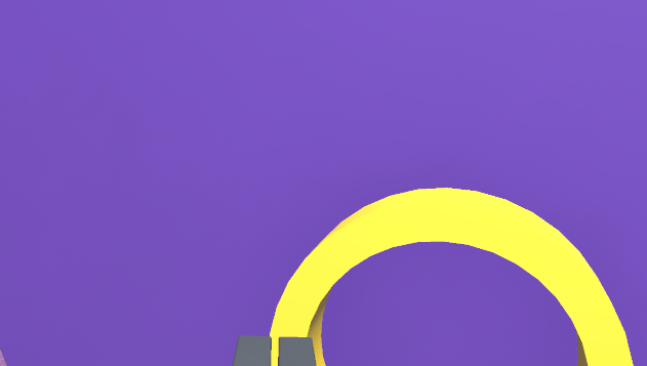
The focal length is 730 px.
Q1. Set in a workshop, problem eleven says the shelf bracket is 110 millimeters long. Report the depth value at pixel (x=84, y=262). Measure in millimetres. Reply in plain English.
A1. Around 247 millimeters.

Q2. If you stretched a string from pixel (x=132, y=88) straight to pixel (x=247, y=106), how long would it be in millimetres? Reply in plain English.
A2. Looks like 39 millimeters.

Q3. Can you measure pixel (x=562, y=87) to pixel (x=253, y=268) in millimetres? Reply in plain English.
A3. About 107 millimeters apart.

